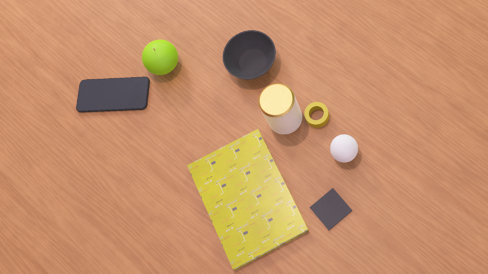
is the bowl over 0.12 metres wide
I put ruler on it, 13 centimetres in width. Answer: Yes
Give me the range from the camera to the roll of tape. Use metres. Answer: 1.87 metres
